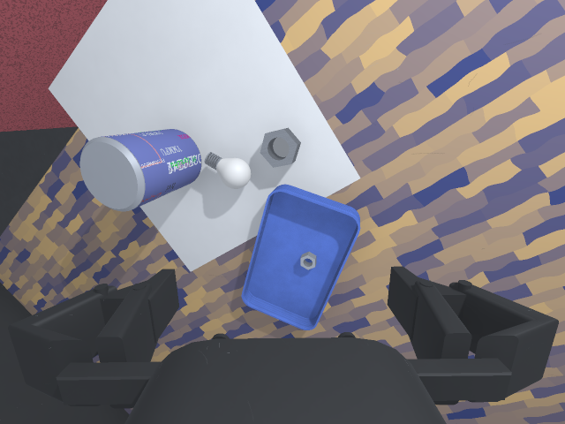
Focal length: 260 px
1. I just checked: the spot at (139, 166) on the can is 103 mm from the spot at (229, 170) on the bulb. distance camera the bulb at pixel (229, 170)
approx. 335 mm
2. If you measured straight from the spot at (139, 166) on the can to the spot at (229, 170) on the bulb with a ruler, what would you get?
103 mm
